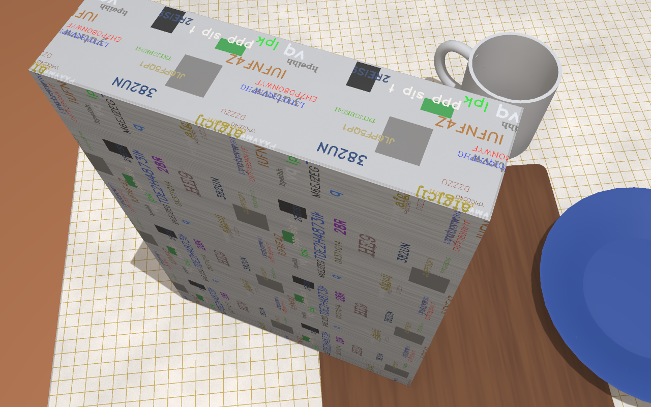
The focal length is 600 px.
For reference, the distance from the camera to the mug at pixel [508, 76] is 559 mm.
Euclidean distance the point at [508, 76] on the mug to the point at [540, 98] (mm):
84
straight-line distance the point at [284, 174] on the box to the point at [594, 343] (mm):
333
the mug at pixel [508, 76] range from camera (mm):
559
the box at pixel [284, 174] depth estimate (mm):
242
